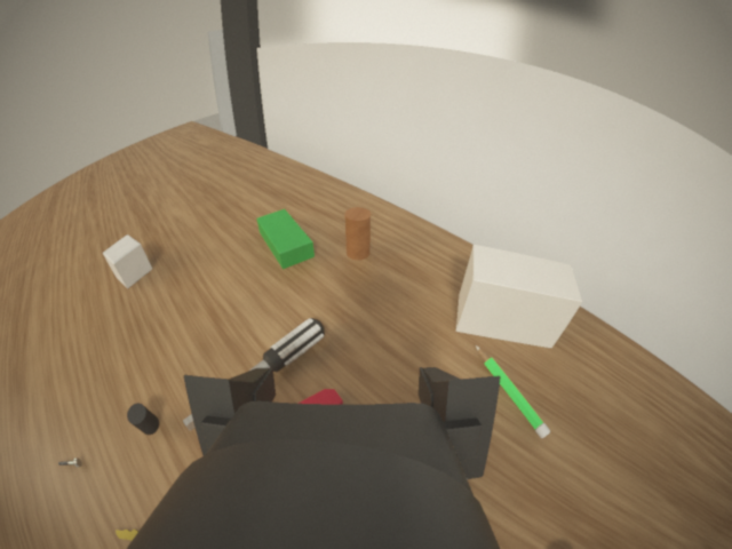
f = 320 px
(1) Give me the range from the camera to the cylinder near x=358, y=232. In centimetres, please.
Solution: 28.4
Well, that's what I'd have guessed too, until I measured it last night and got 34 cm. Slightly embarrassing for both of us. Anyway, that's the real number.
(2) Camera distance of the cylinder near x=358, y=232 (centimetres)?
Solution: 34
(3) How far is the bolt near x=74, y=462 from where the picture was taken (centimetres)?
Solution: 15.7
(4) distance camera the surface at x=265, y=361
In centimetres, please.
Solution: 24.5
